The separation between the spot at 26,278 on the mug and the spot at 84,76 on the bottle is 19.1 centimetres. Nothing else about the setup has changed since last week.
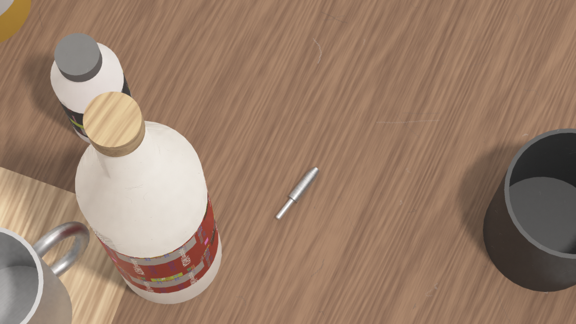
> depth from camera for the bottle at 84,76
98.6 centimetres
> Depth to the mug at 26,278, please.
107.5 centimetres
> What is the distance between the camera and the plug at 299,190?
108.9 centimetres
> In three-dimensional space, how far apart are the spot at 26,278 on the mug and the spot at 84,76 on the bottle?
19.1 centimetres
